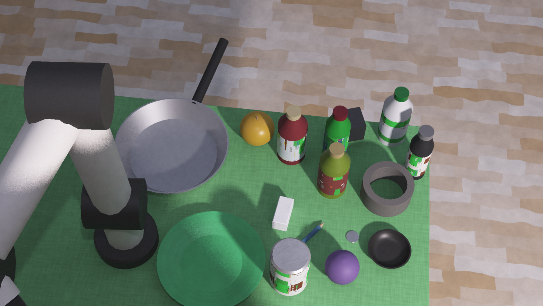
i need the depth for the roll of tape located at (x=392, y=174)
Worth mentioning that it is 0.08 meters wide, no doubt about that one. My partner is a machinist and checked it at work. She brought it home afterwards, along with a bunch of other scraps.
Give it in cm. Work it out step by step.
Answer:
True size ≈ 8.0 cm (given)
Endpoints: (362, 180), (411, 197)
Size in pixels = sqrt((411 - 362)^2 + (197 - 180)^2) = 52 px
Focal length ≈ 750 px
Distance = focal length * true size / size in pixels = 750 * 8.0 / 52 = 115.4 cm
